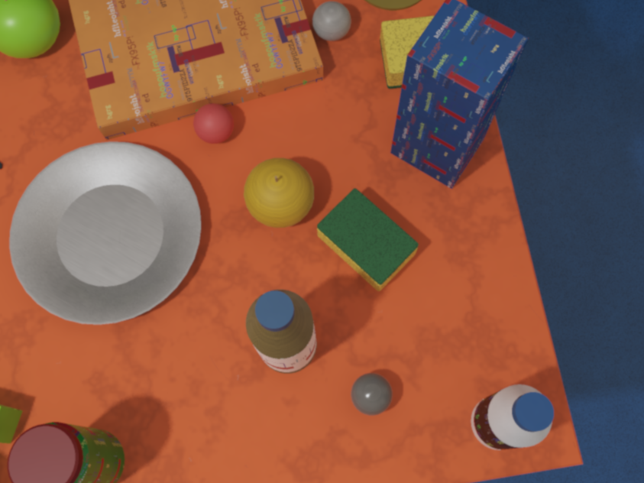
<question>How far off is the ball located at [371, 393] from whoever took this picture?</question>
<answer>around 69.6 cm</answer>
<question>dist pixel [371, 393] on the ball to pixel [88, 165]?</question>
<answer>around 38.1 cm</answer>
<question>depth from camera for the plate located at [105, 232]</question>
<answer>around 78.4 cm</answer>
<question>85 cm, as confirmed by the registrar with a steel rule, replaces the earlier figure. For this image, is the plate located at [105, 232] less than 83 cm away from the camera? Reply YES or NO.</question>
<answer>NO</answer>
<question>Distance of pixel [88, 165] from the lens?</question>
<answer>around 86.3 cm</answer>
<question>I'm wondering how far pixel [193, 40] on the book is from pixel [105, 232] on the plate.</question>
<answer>around 24.9 cm</answer>
